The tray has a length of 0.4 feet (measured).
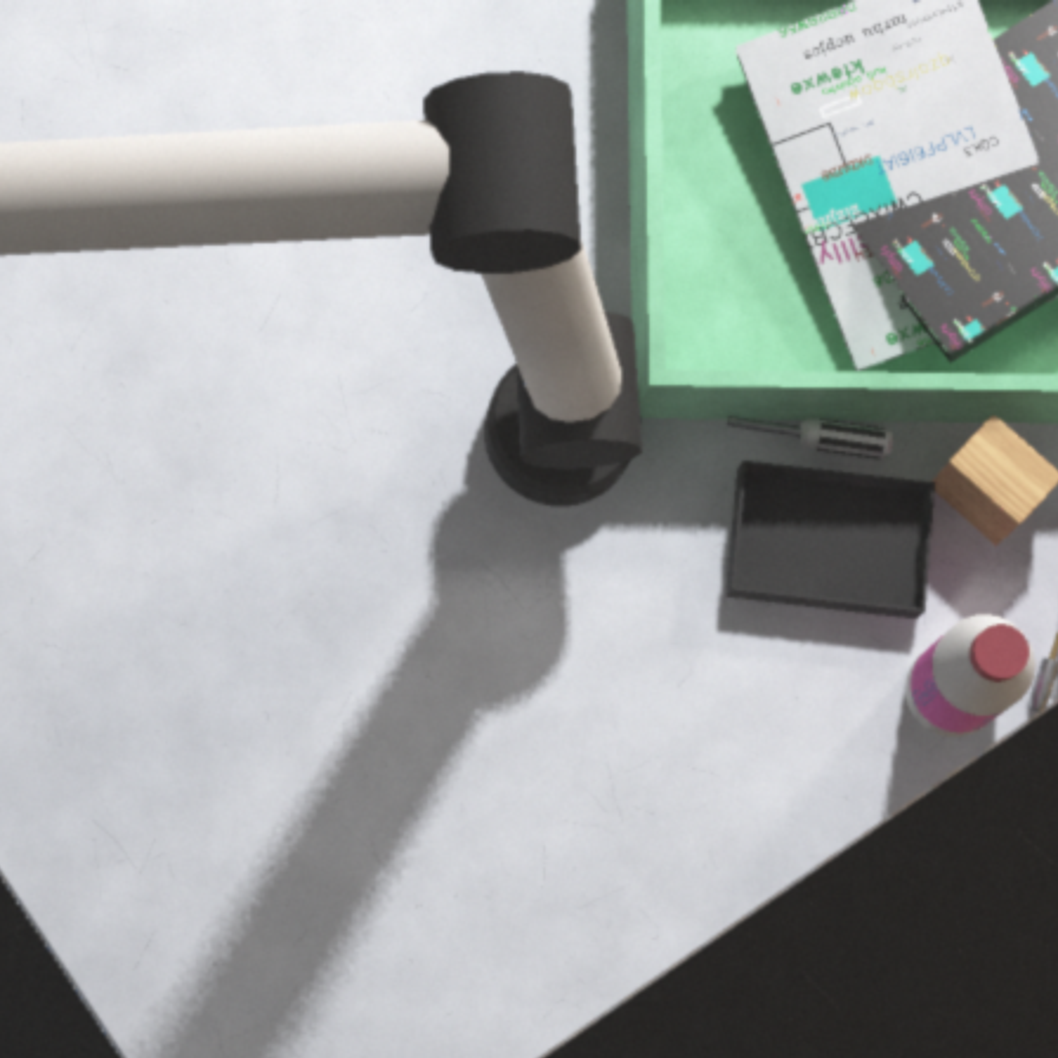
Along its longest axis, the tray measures 0.4 feet.
